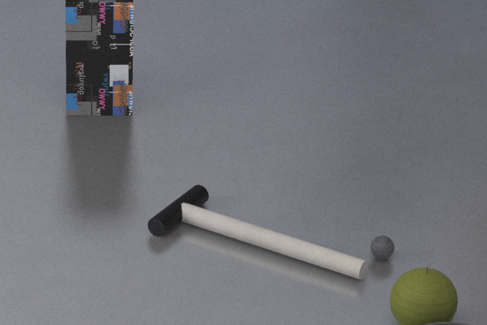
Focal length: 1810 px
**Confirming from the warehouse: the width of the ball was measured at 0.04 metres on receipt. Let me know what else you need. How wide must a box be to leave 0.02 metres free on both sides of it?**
0.08 metres

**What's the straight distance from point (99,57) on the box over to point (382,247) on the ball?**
0.76 metres

